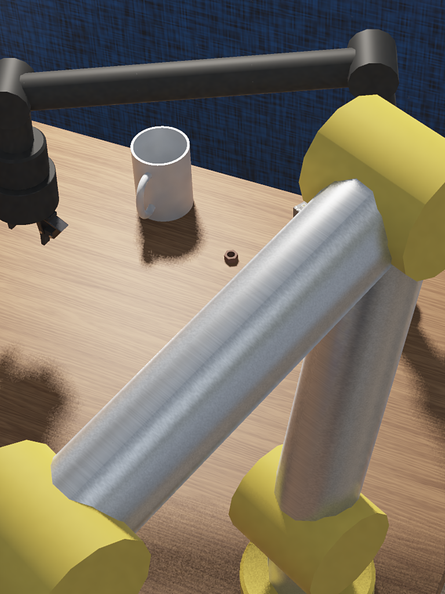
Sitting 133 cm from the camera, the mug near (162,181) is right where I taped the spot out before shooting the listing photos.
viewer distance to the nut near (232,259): 132 cm
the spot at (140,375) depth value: 77 cm
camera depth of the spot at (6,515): 72 cm
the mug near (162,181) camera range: 133 cm
